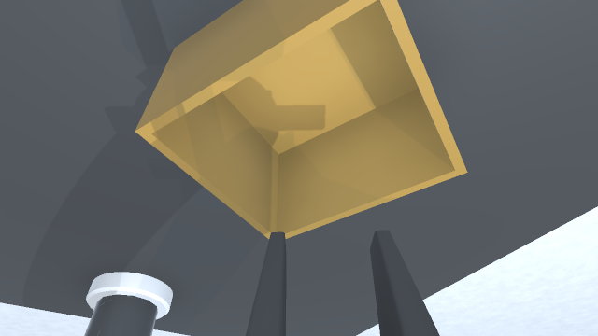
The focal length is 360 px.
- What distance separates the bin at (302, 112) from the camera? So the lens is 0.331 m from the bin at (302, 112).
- 0.331 m
